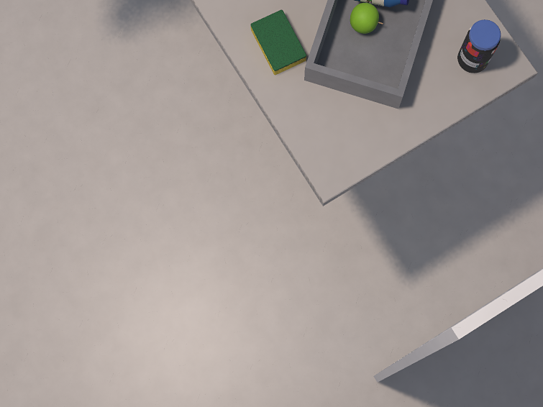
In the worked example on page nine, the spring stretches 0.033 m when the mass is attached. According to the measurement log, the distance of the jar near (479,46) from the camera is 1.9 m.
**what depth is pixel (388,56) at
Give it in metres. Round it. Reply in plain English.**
It's 2 m away.

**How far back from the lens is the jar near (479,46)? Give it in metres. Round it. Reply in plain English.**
Depth: 1.9 m.

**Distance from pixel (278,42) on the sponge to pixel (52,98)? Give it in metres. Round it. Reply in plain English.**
It comes to 1.2 m.

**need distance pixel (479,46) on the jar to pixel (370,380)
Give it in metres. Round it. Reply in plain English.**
It comes to 1.2 m.

